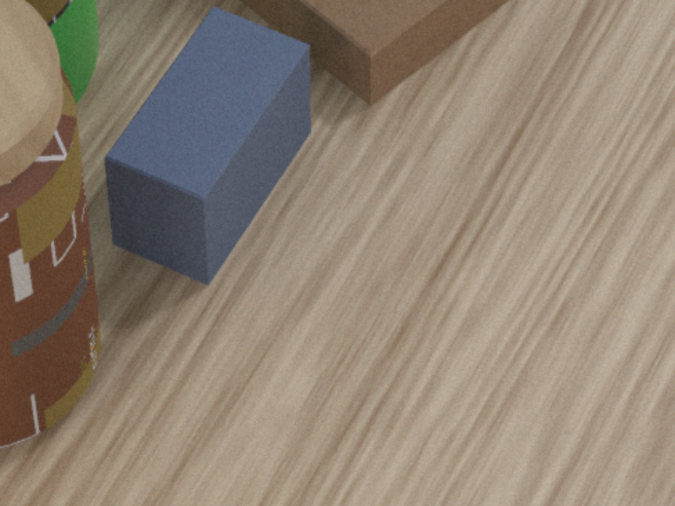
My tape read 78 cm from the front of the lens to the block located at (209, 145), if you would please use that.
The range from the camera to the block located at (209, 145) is 78 cm.
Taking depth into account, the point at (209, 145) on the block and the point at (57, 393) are 7.4 cm apart.
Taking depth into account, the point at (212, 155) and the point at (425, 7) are 8.5 cm apart.
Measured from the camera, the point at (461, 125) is 83.2 cm away.
